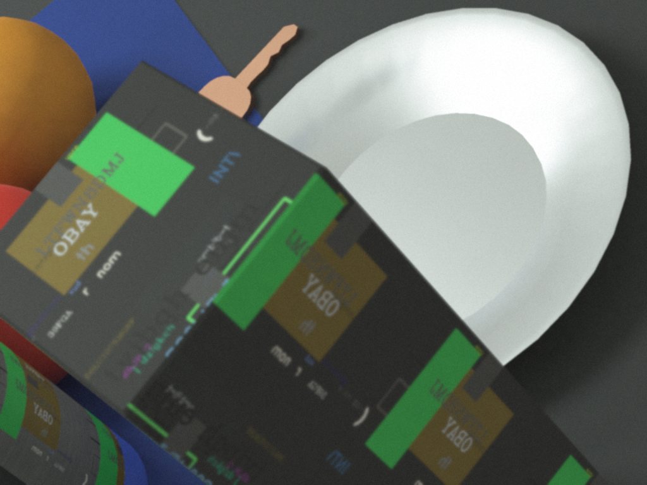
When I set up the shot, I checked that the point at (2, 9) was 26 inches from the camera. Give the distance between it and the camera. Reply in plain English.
Relative to the camera, the point at (2, 9) sits at a depth of 26 inches.
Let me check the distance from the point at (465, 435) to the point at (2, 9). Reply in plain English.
From the point at (465, 435) to the point at (2, 9) it is 13.4 inches.
